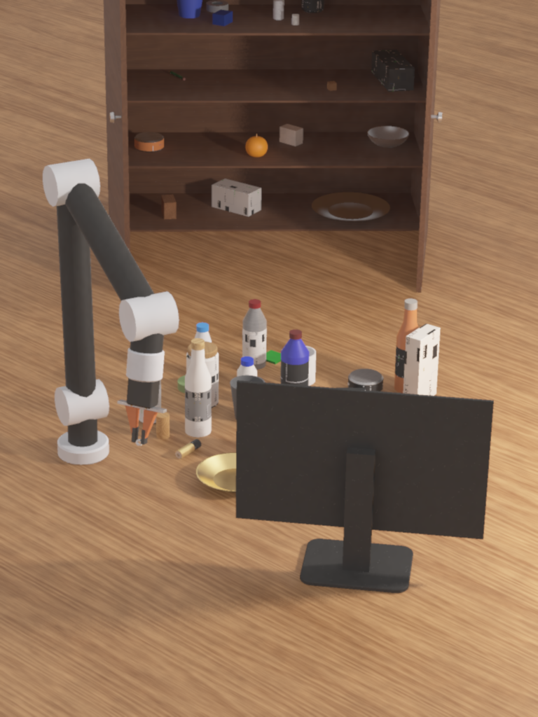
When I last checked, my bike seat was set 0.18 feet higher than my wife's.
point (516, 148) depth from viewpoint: 20 feet.
